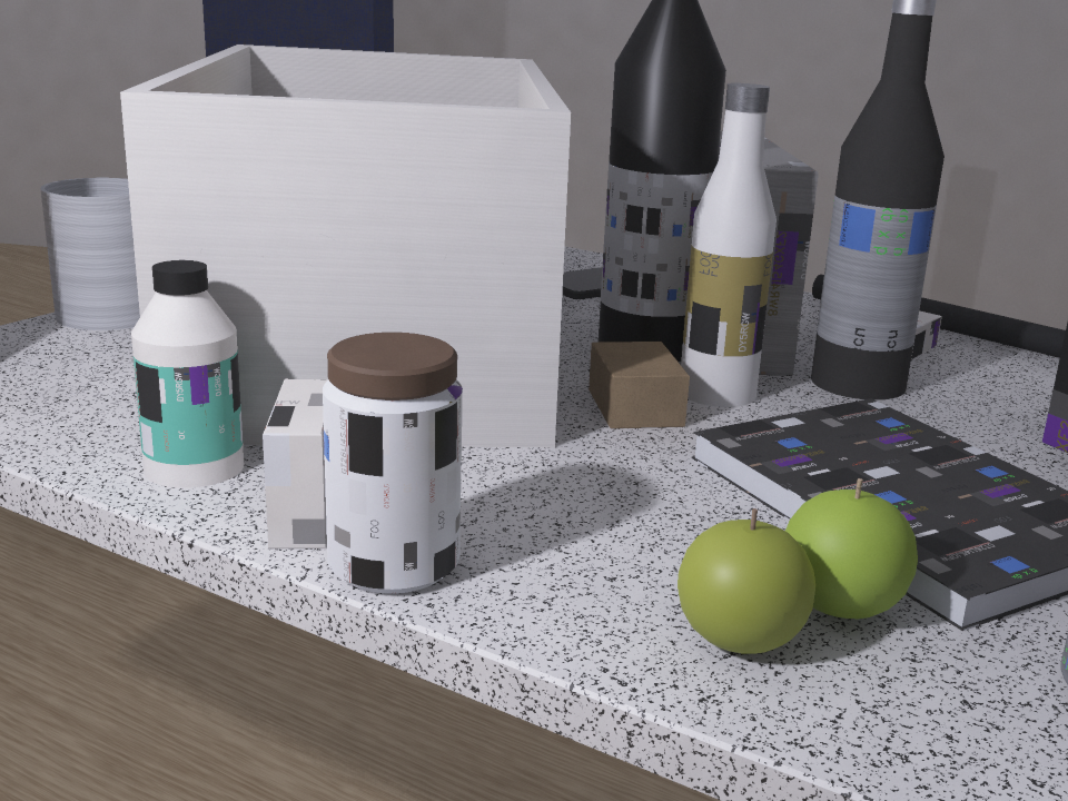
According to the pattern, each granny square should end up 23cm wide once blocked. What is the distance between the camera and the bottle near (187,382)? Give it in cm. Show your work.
True size ~ 13.3 cm
Opposite edges: (179, 261), (193, 486)
Apparent size = sqrt((193 - 179)**2 + (486 - 261)**2) = 225 px
Focal length ~ 1140 px
Depth = focal length * true size / apparent size = 1140 * 13.3 / 225 = 67.4 cm
